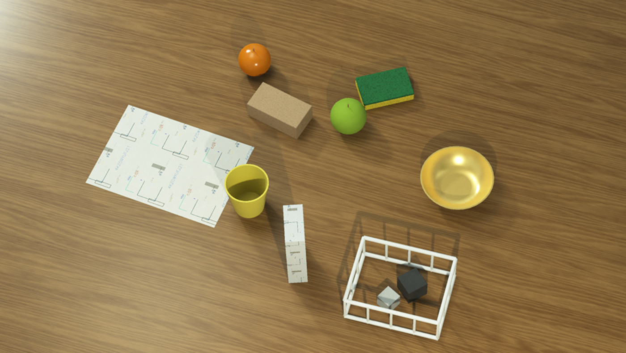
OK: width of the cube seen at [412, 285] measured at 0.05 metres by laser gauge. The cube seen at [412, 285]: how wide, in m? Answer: 0.05 metres
